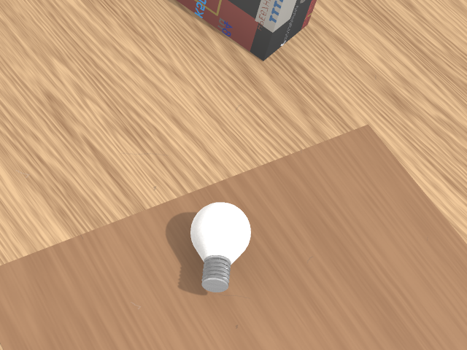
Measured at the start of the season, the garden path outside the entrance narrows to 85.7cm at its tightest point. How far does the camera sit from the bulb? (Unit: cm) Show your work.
Actual size ≈ 2.7 cm
Endpoints: (190, 233), (239, 256)
Size in pixels = √((239 − 190)² + (256 − 233)²) = 54 px
Focal length ≈ 790 px
Depth = focal length × actual size / size in pixels = 790 × 2.7 / 54 = 39.5 cm
